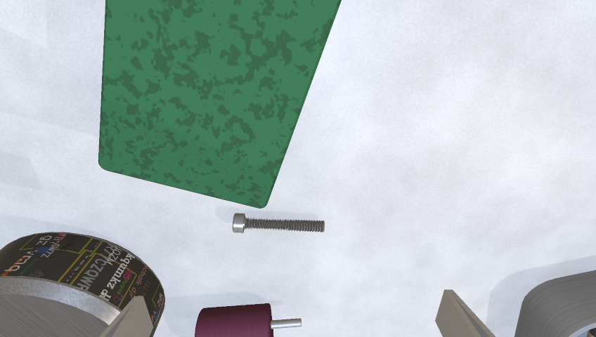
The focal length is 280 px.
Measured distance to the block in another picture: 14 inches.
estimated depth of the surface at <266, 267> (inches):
6
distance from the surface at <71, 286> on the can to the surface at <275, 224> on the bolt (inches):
3
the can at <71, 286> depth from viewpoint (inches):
4
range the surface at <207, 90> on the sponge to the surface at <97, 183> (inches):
3
